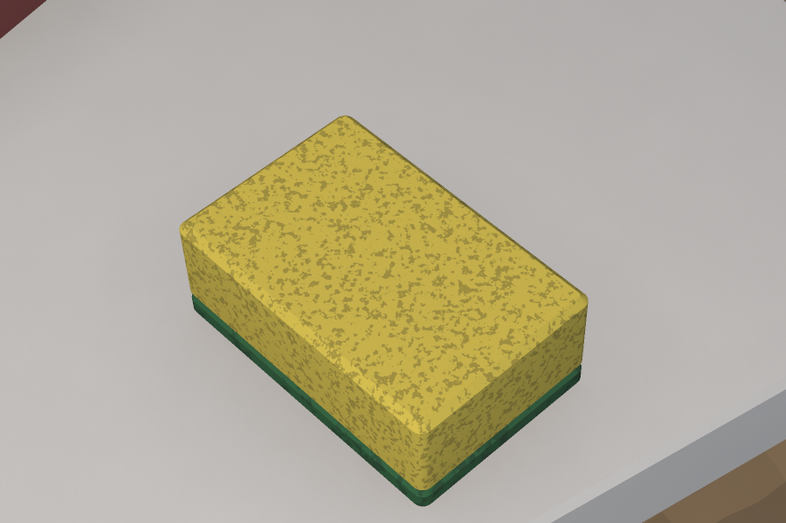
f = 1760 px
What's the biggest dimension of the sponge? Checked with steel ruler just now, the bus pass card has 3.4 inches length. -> 3.6 inches
